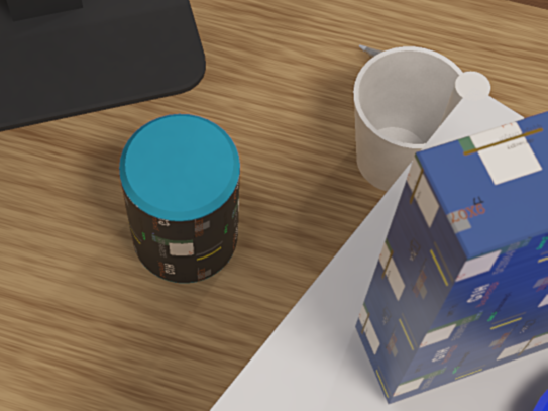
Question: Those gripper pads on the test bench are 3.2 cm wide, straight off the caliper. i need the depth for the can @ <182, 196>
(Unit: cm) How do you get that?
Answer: Real size ≈ 7.0 cm
Edges: (124, 198), (238, 198)
Apparent size = 238 - 124 = 114 px
Focal length ≈ 1030 px
Depth = focal length × real size / apparent size = 1030 × 7.0 / 114 = 63.2 cm
